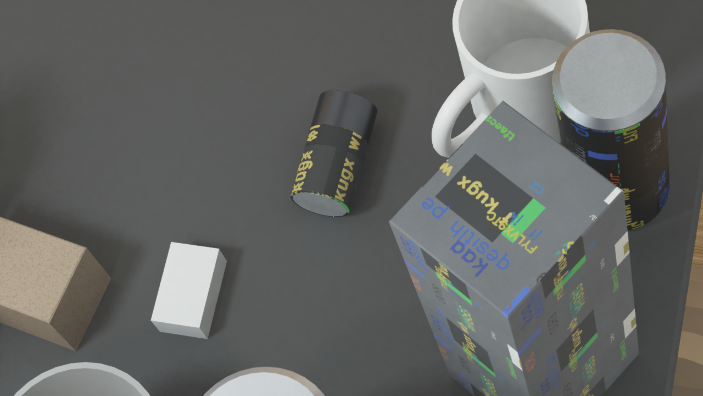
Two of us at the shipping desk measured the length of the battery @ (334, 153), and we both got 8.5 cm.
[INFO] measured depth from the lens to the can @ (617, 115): 109.3 cm.
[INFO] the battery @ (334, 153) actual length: 8.5 cm.
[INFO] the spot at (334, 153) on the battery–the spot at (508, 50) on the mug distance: 15 cm.
